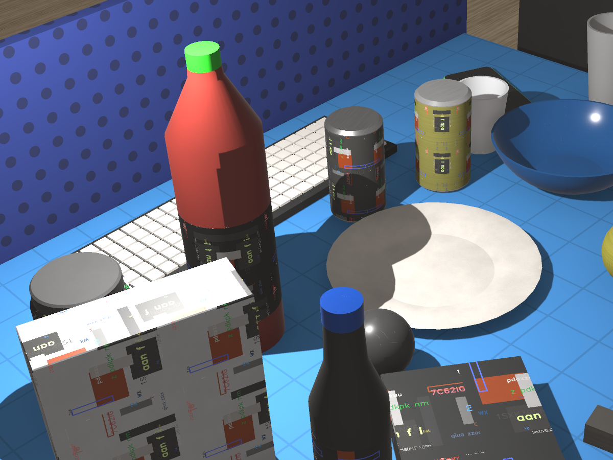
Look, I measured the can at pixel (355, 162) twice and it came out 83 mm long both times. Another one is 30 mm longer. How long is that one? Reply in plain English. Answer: That comes to 113 mm.
